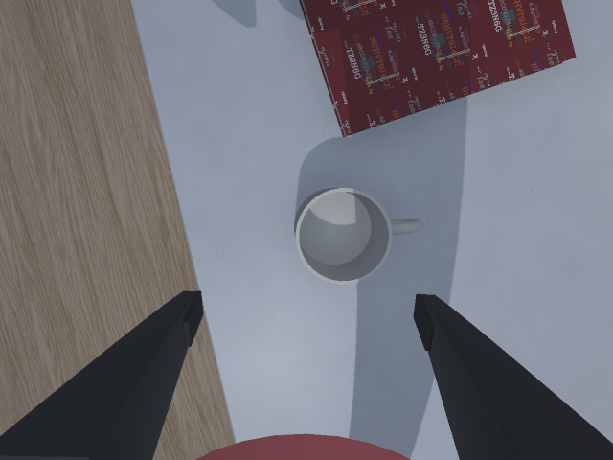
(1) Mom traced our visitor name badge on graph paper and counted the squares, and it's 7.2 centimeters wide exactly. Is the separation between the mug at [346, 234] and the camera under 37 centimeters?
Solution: No.
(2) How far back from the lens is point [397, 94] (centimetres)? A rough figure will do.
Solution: 43
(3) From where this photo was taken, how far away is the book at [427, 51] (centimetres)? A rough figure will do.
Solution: 43
